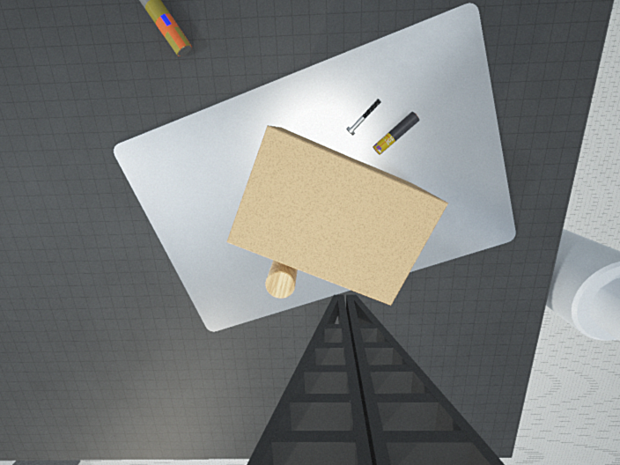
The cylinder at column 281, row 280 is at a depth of 26 cm.
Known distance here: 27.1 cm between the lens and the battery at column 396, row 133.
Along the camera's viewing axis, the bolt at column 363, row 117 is 27.1 cm out.
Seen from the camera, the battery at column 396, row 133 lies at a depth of 27.1 cm.
